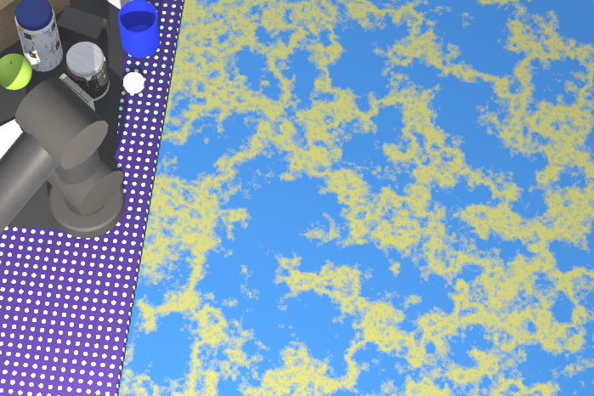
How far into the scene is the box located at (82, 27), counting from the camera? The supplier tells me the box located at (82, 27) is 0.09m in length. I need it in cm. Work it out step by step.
Physical size ≈ 9.0 cm (as stated)
Edges: (58, 20), (107, 37)
Size in the image = √((107 − 58)² + (37 − 20)²) = 52 px
Focal length ≈ 1620 px
Distance = focal length × physical size ÷ size in the image = 1620 × 9.0 ÷ 52 = 280.4 cm
